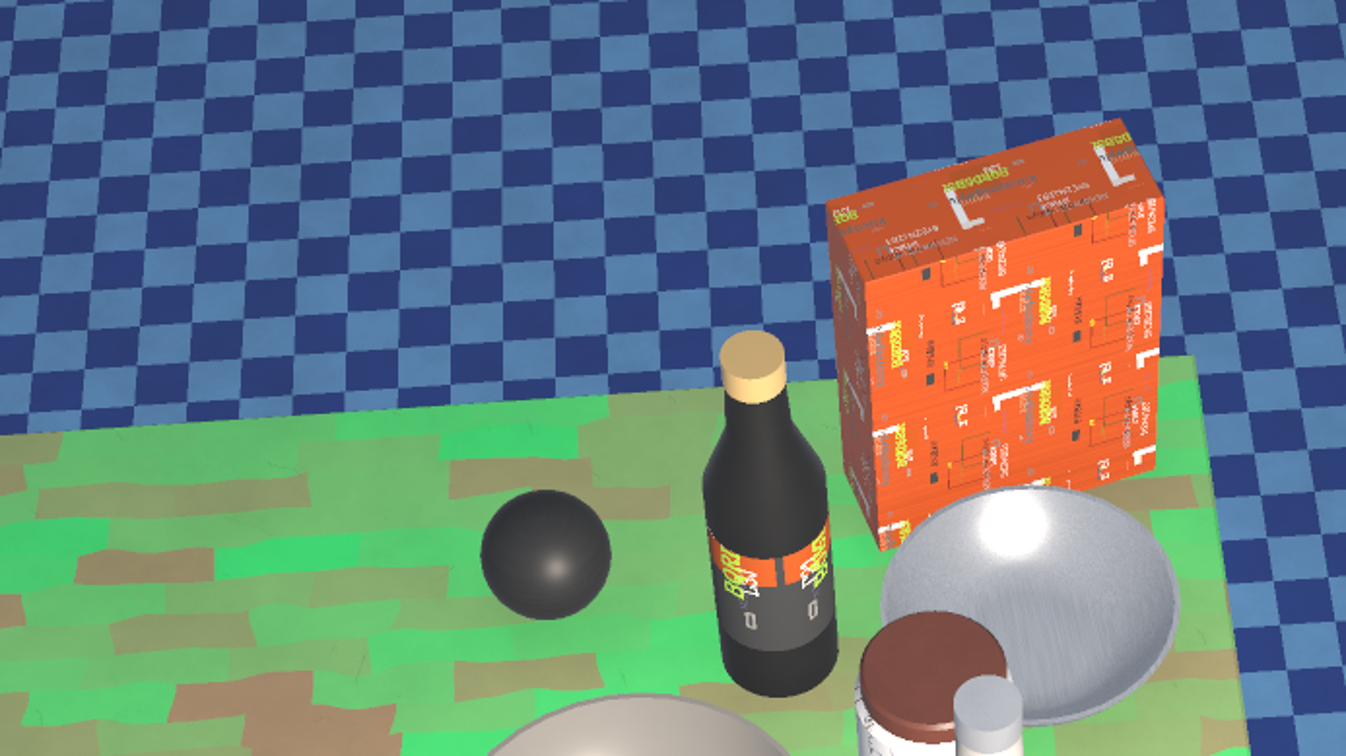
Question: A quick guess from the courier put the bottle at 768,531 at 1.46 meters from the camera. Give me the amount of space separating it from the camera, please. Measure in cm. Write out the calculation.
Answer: Physical size ~ 5.9 cm
Endpoints: (705, 520), (827, 507)
Apparent size = sqrt((827 - 705)**2 + (520 - 507)**2) = 123 px
Focal length ~ 3870 px
Depth = focal length * physical size / apparent size = 3870 * 5.9 / 123 = 185.6 cm
